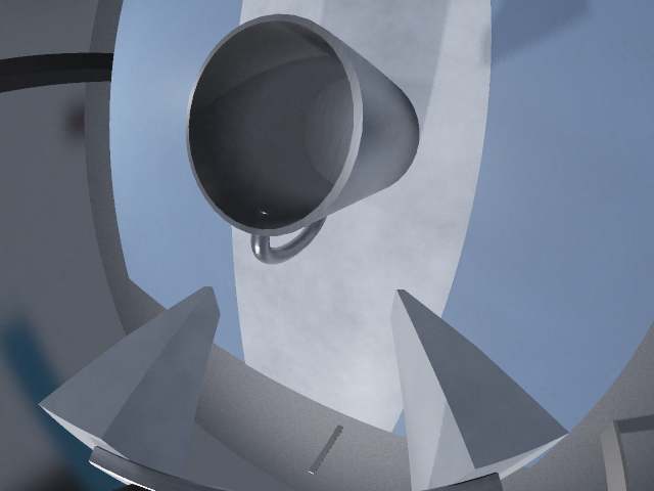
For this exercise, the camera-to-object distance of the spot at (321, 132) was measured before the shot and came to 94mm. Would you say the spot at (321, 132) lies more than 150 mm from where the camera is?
No.
